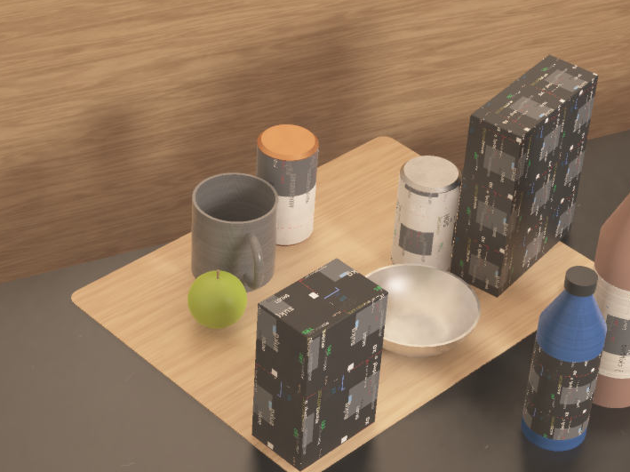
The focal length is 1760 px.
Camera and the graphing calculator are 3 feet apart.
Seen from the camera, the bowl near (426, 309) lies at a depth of 6.1 feet.
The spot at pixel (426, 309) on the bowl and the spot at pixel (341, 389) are 0.8 feet apart.
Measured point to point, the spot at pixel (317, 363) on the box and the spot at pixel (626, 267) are 1 foot apart.
